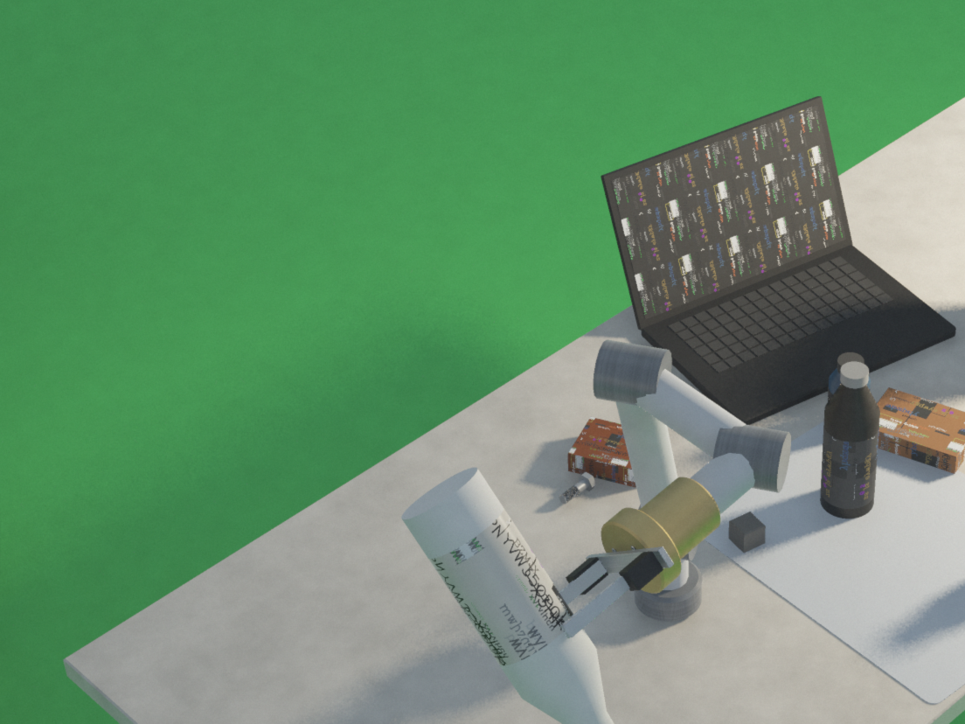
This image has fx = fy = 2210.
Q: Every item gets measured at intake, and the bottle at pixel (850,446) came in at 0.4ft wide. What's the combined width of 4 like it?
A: 1.6ft.
